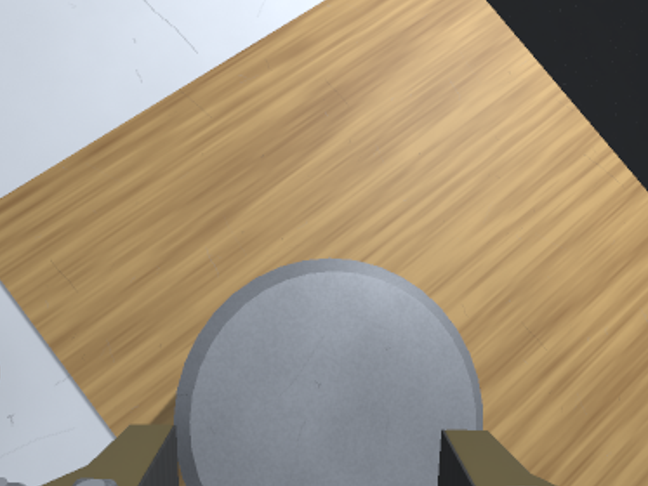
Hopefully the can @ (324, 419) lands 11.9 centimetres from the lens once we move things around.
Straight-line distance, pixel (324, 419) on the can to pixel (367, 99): 18.8 centimetres.
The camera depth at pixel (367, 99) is 24.4 centimetres.
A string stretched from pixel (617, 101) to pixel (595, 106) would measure 6.9 centimetres.
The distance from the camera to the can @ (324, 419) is 9.7 centimetres.
